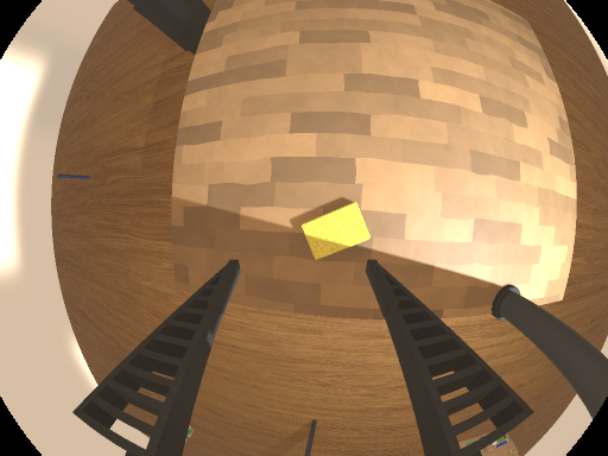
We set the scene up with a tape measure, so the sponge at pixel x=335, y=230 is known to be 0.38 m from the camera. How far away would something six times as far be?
2.28 m

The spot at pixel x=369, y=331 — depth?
about 1.049 m

